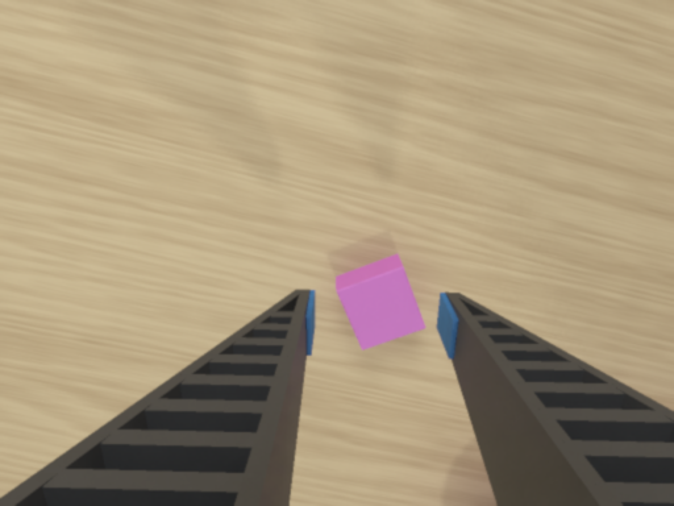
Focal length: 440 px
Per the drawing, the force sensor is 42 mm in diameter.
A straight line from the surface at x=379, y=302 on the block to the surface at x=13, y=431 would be 169 mm long.
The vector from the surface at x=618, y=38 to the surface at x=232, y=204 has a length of 137 mm.
